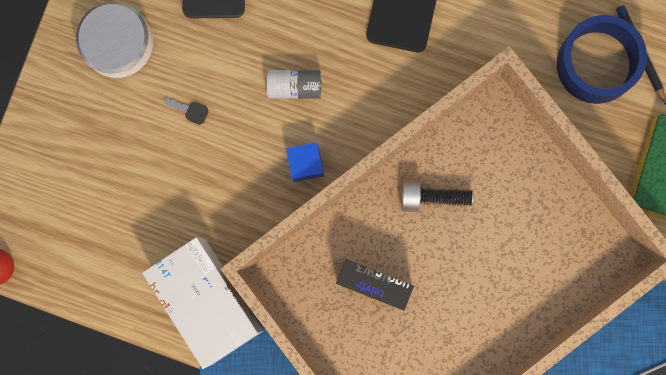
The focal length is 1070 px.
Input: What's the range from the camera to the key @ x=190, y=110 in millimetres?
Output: 1264
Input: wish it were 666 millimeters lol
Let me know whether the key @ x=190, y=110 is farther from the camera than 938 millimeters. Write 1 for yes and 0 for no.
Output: 1
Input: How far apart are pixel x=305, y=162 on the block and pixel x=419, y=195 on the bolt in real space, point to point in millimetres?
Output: 135
